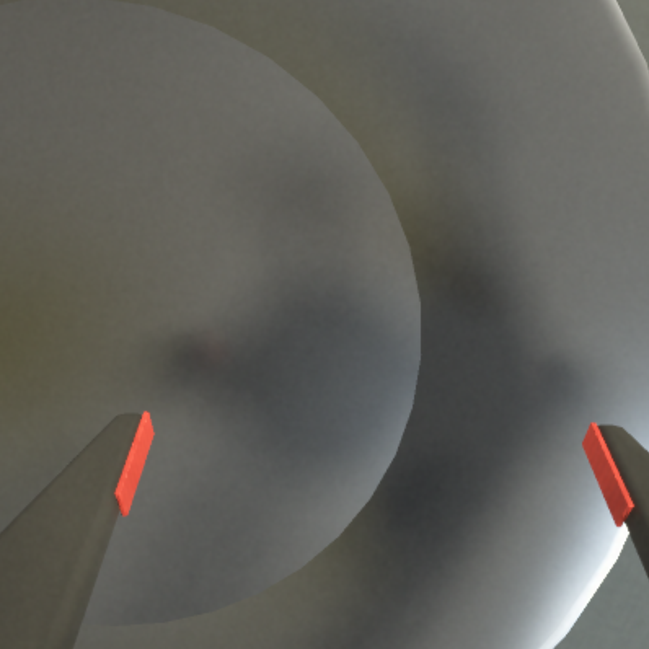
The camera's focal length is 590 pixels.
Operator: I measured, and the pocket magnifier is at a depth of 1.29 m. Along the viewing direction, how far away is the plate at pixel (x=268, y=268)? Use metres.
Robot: Seen from the camera, the plate at pixel (x=268, y=268) lies at a depth of 0.133 m.
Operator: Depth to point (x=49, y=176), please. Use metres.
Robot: Along the camera's viewing axis, point (x=49, y=176) is 0.128 m out.
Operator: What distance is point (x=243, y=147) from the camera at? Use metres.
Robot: Point (x=243, y=147) has a depth from the camera of 0.127 m.
